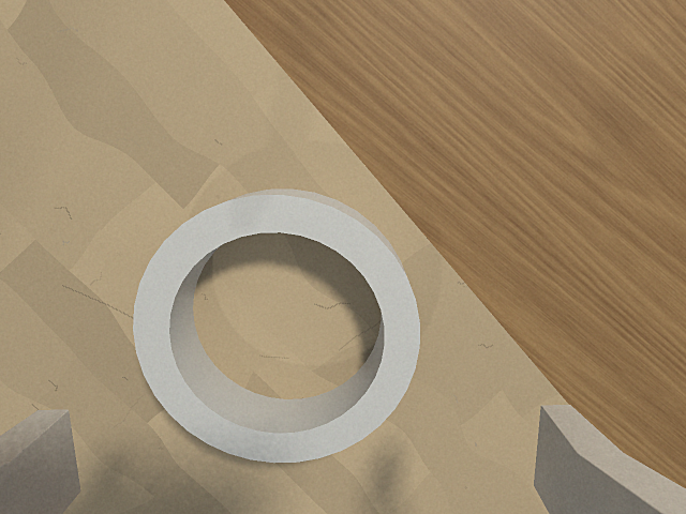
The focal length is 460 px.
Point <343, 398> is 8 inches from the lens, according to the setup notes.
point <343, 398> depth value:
8 inches
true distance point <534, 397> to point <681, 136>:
5 inches
